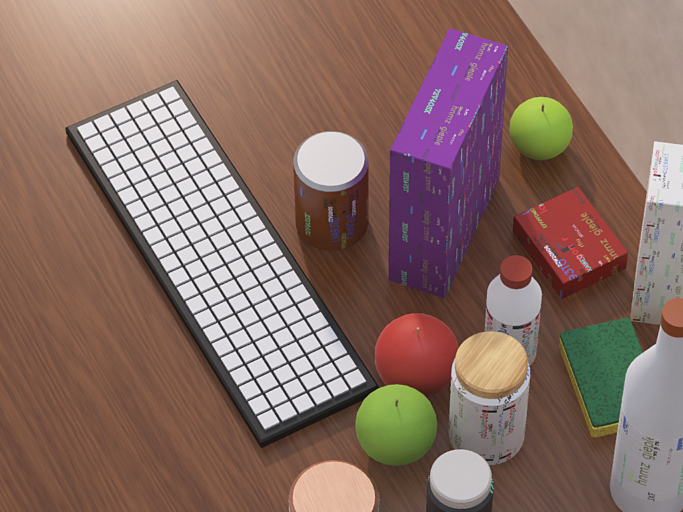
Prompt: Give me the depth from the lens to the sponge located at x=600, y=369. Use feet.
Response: roughly 8.8 feet

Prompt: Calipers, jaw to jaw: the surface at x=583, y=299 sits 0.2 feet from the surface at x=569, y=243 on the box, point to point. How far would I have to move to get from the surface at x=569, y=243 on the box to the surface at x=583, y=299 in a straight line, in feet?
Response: 0.2 feet

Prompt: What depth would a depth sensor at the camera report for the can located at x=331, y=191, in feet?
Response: roughly 9.4 feet

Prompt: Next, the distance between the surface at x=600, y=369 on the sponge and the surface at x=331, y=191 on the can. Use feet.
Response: roughly 1.1 feet

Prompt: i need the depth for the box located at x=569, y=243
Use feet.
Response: roughly 9.6 feet

